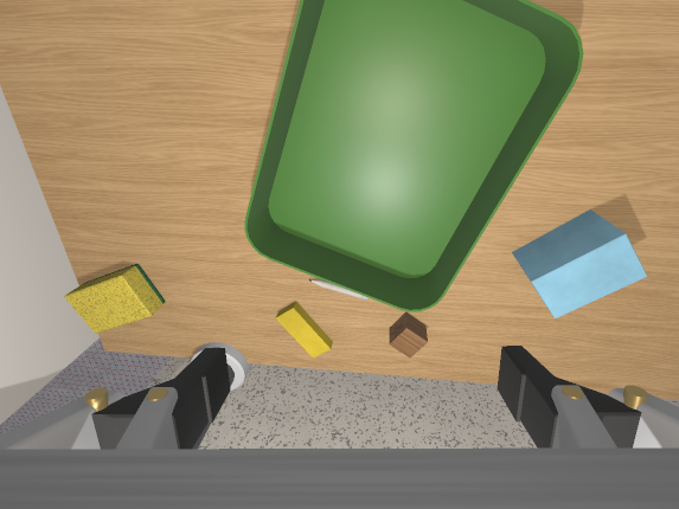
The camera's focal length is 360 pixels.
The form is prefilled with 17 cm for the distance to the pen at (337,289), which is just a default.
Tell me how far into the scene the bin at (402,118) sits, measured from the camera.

38.6 cm.

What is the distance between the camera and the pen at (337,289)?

49 cm.

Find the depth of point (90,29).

39.7 cm.

